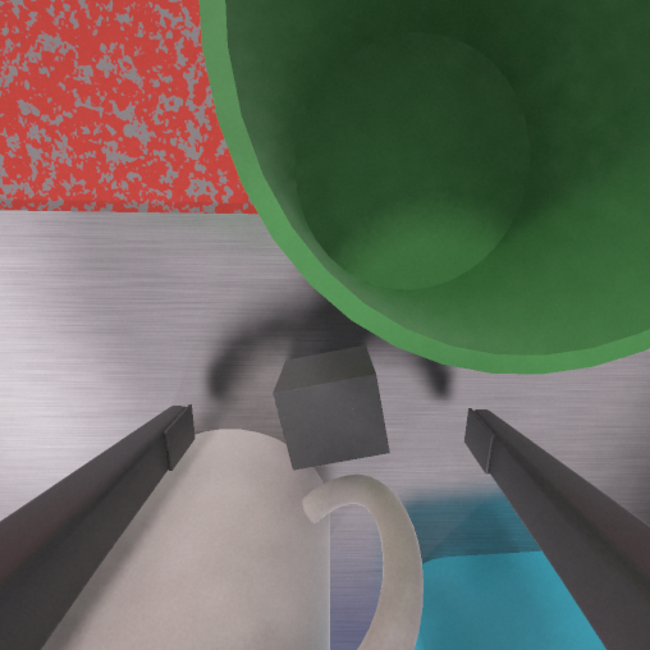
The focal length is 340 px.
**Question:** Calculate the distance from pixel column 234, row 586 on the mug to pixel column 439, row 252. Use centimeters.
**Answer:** 12 cm

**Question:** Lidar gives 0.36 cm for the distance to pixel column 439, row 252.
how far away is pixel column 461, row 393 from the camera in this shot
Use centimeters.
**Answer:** 14.1 cm

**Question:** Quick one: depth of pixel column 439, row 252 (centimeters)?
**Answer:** About 12.4 cm, going by the photo. Is 0.36 cm a typo?

